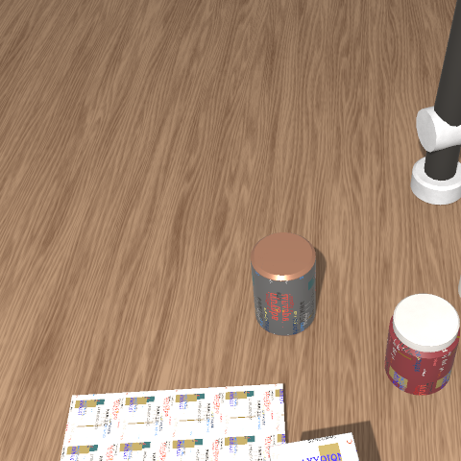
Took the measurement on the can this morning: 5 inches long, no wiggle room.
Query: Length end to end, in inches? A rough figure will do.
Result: 5
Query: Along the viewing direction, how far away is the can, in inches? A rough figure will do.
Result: 32
